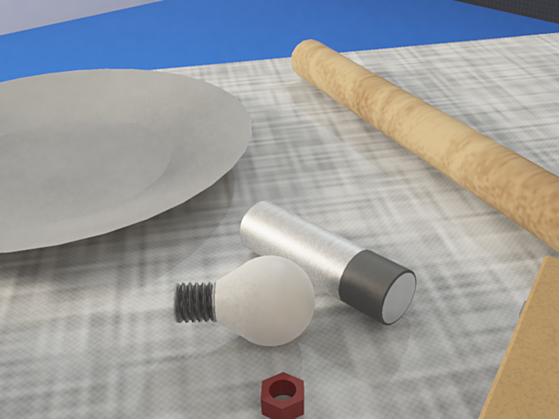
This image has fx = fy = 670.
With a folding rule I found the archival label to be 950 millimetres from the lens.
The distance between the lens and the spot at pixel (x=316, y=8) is 3724 millimetres.
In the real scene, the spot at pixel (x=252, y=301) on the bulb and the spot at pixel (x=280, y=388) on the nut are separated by 28 millimetres, point to point.
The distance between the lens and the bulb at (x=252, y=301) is 209 millimetres.
